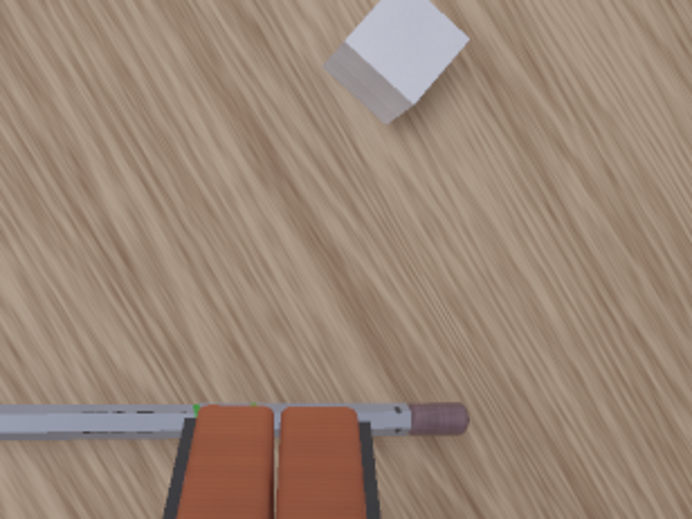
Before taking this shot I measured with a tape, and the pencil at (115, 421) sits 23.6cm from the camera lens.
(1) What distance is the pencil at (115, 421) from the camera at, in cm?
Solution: 23.6cm
